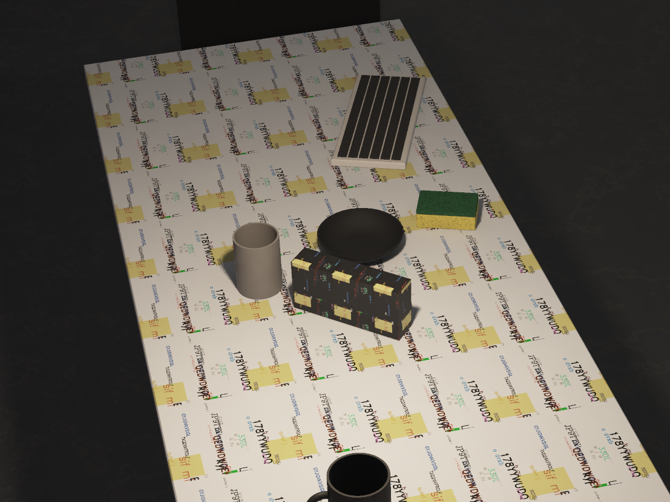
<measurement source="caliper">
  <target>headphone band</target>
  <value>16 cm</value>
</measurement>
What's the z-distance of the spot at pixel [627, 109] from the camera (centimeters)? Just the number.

432

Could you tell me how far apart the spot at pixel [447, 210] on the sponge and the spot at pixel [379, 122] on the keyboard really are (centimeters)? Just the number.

32

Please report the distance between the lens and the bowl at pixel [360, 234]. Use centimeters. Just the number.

262

